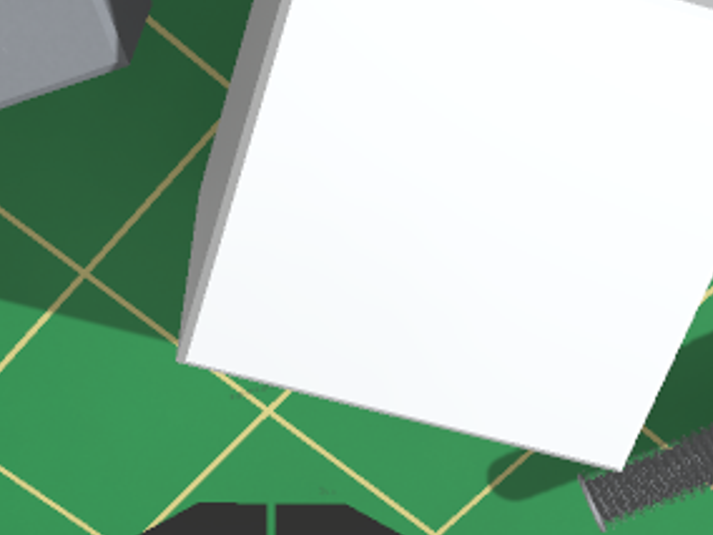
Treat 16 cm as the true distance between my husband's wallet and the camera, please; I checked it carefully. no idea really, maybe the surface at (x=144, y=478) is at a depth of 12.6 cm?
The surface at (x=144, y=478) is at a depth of 20.9 cm.
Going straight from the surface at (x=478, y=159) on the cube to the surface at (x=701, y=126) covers 2.3 cm.
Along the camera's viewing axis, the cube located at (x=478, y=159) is 13.1 cm out.
